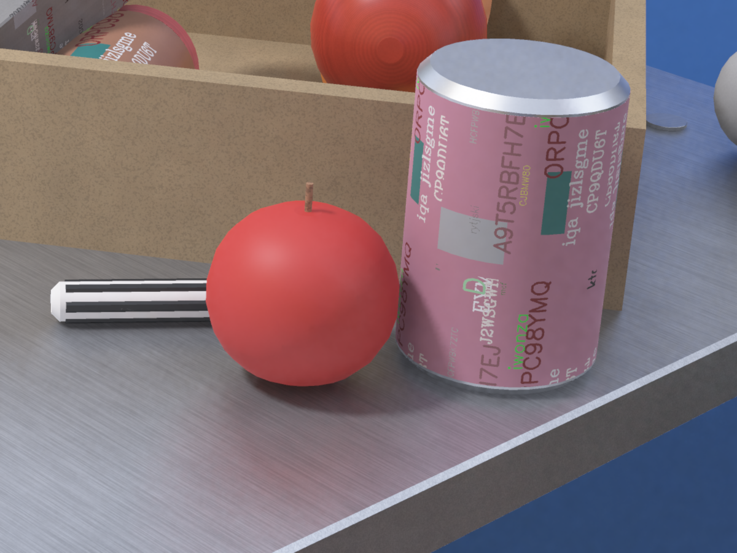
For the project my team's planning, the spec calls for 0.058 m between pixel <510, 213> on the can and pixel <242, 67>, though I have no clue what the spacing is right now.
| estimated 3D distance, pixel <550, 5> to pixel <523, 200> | 0.376 m |
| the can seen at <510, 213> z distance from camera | 0.678 m |
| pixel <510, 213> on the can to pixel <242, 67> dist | 0.364 m |
